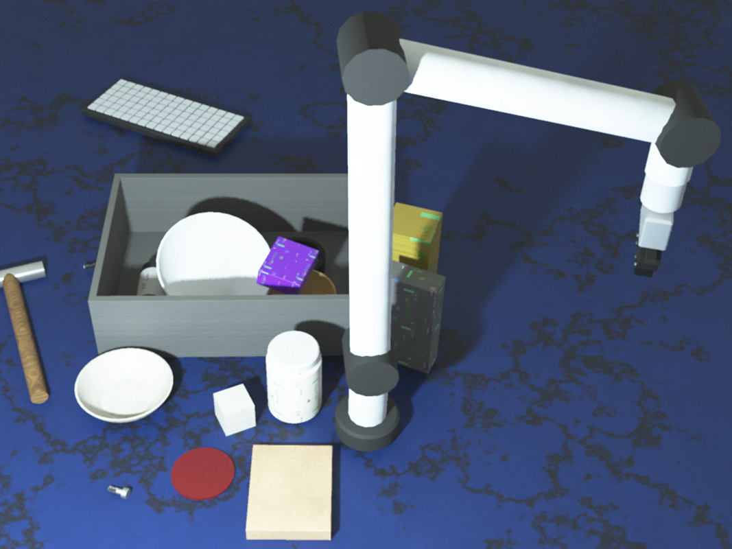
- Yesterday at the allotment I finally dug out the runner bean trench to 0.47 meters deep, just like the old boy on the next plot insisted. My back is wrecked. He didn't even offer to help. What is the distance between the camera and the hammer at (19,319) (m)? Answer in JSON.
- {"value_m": 1.67}
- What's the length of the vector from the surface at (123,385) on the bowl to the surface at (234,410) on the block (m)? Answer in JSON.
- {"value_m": 0.19}
